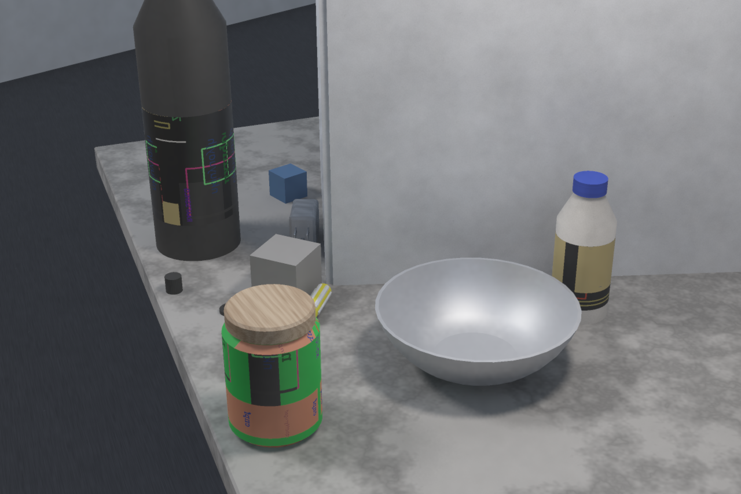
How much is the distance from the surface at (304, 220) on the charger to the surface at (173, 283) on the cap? 15.3cm
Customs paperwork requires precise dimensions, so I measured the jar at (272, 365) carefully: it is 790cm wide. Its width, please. Roughly 7.1cm. The 790cm figure must have the wrong number or unit.
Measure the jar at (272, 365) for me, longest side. 12.3cm
